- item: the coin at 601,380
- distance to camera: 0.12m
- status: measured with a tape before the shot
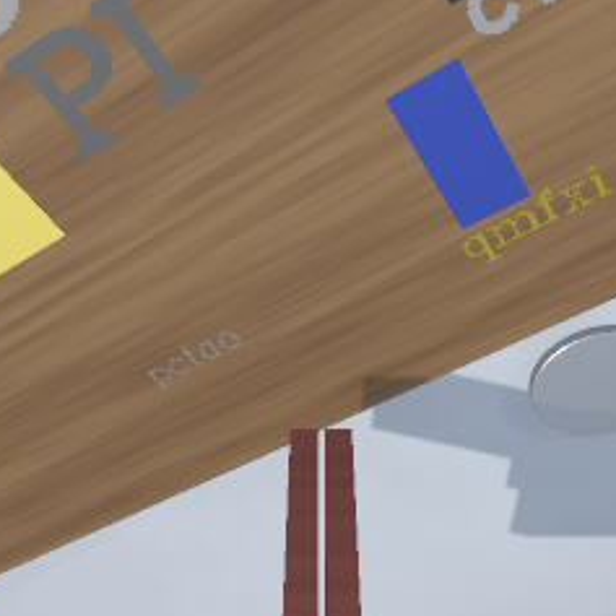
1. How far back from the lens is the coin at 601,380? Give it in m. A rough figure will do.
0.12
